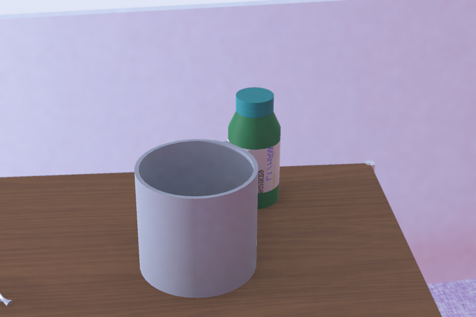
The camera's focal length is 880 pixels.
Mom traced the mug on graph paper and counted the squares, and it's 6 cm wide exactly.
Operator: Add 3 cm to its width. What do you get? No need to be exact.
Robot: 9 cm
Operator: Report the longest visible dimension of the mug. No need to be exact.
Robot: about 8 cm
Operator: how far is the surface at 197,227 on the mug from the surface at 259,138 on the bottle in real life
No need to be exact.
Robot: about 9 cm
